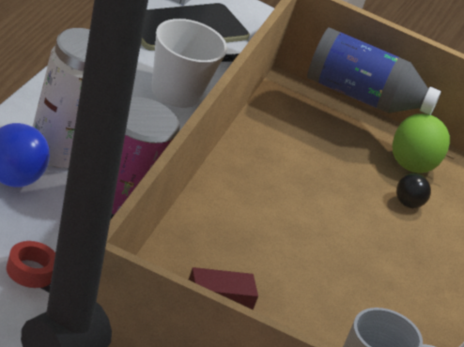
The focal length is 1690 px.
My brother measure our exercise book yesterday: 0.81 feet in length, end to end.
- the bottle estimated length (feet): 0.5
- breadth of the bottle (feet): 0.2
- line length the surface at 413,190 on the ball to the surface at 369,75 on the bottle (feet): 0.5
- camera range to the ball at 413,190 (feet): 6.2
